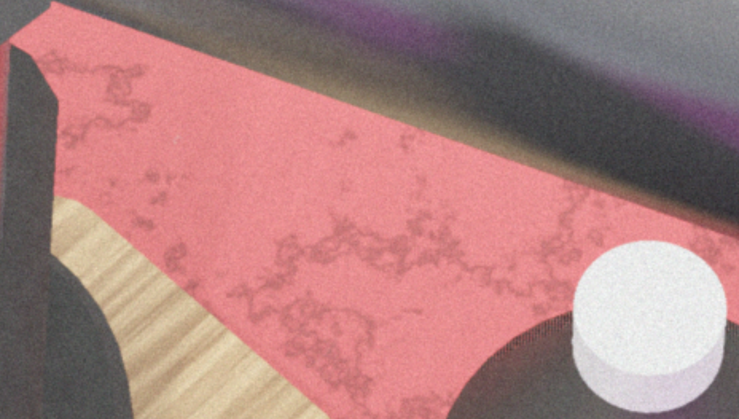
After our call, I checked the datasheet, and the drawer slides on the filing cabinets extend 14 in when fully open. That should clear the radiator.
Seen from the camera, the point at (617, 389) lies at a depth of 38.8 in.
